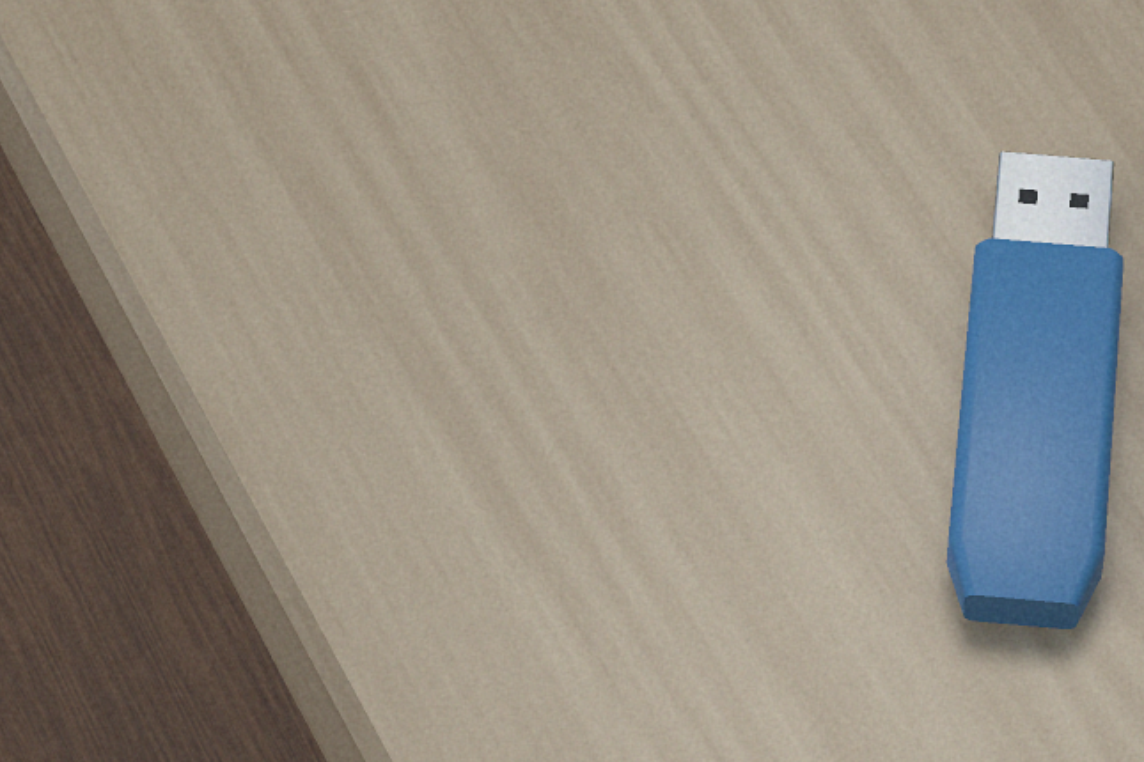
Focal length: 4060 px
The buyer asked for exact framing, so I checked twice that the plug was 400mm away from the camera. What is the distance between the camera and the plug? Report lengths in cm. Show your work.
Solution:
Depth ≈ 40.0 cm, as given
Answer: 40.0 cm
